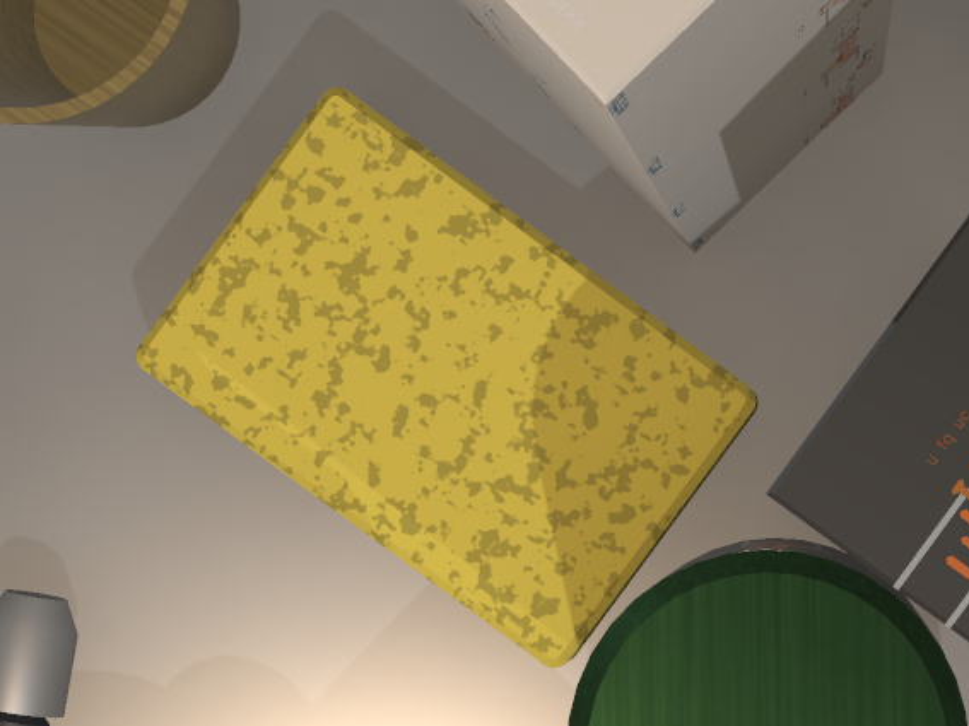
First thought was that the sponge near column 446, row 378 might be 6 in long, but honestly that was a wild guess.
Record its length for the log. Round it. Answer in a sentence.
I'd put the sponge near column 446, row 378 at 4 in.

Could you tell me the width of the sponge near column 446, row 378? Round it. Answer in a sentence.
I'd estimate 3 in.

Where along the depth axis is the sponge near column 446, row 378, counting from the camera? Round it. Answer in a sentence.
That's 27 in.

